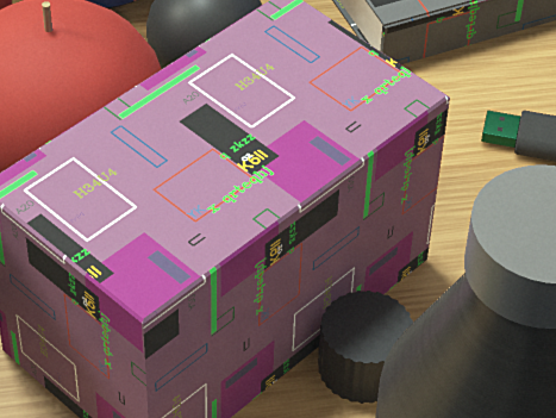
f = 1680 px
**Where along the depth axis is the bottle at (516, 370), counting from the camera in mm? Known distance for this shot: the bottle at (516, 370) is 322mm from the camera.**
322mm, going by the figure you gave.

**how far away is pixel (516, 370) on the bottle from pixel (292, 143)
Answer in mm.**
I get 169mm.

